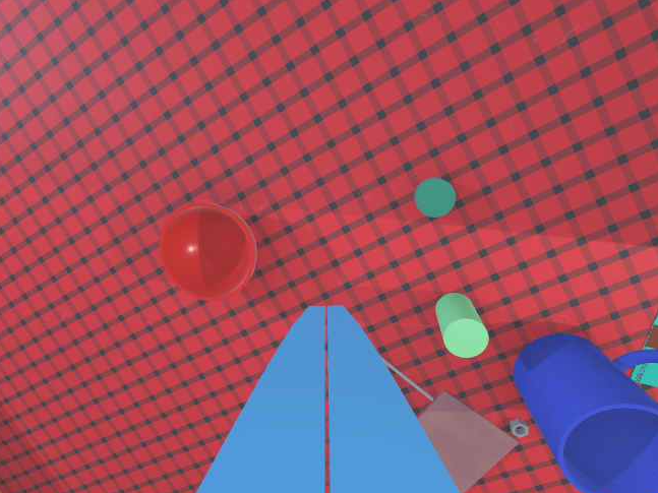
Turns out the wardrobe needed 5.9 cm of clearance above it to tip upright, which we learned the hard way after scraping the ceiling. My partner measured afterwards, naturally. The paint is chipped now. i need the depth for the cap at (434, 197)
27.7 cm.
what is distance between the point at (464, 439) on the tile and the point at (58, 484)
48.4 cm.
